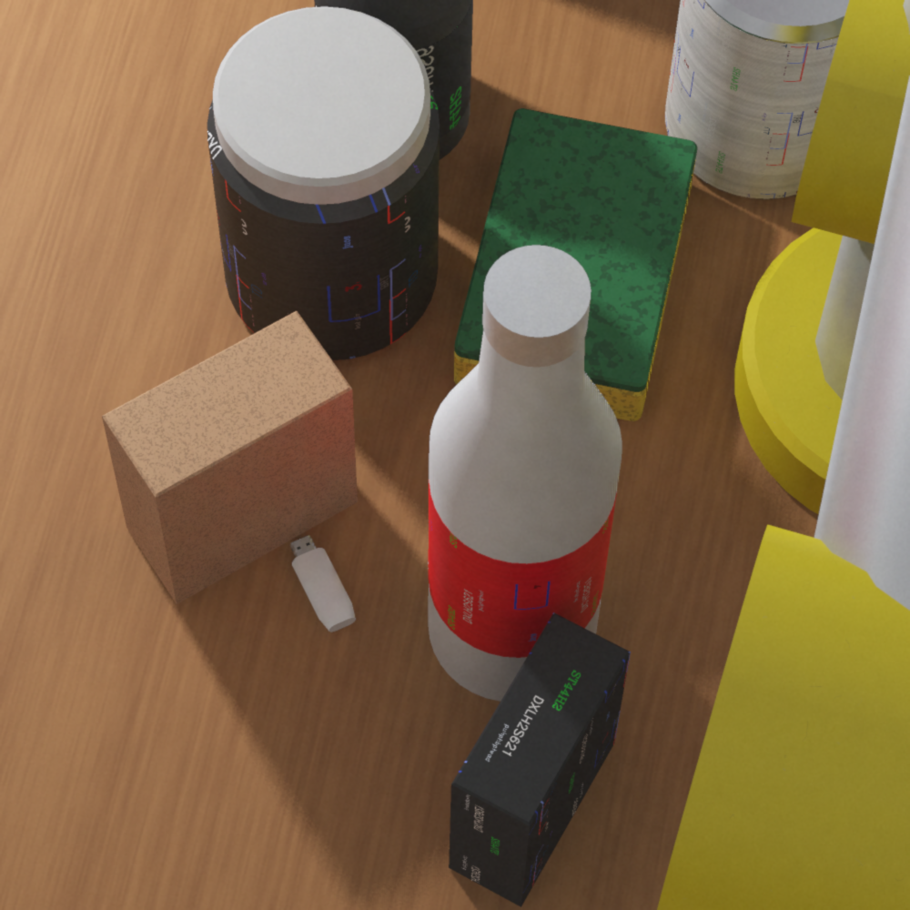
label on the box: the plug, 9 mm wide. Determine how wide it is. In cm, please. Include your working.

Physical size = 0.9 cm (your figure)
Answer: 0.9 cm
